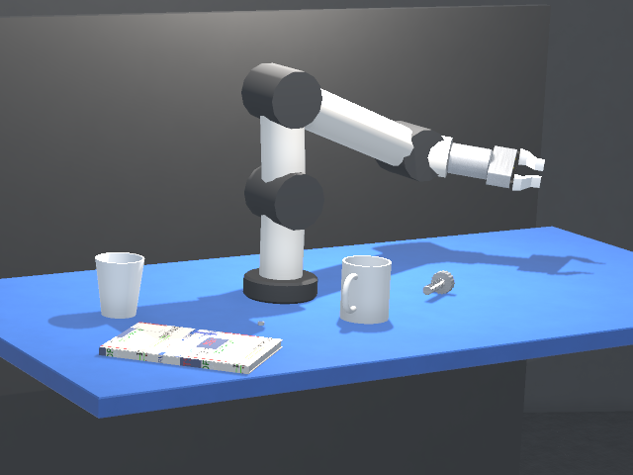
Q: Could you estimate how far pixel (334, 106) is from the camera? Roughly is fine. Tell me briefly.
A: Roughly 11 feet from the viewpoint.
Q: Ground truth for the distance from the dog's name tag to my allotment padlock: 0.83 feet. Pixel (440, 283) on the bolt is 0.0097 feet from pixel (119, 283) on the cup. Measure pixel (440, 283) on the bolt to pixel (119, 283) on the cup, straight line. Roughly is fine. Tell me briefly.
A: It looks closer to 2 feet, so I'd double-check that 0.0097 feet.
